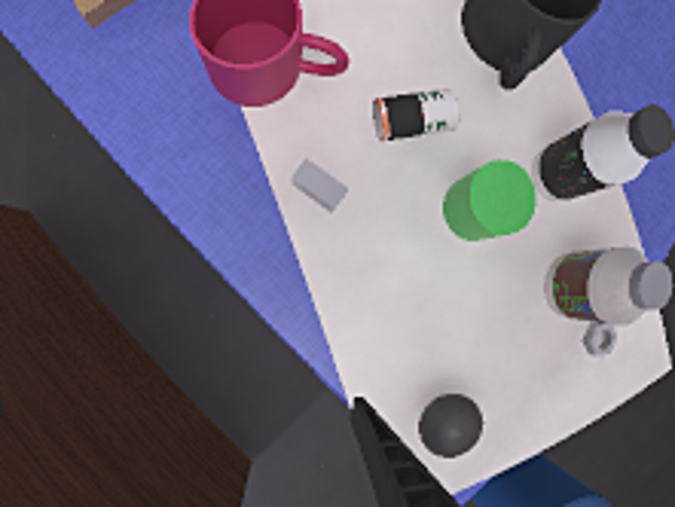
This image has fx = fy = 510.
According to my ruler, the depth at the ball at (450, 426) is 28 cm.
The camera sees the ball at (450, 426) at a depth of 28 cm.
